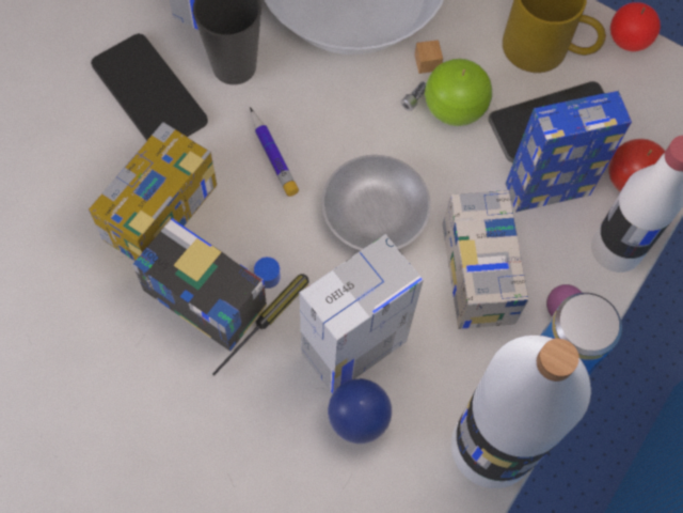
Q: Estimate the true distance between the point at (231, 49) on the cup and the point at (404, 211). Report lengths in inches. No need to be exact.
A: Roughly 11 inches in a straight line.
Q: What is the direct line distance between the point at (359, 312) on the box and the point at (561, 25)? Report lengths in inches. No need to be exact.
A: 18 inches
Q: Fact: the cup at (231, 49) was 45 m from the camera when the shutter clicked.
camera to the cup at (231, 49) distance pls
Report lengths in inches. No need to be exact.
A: About 45 inches, going by the photo. Is 45 m a typo?
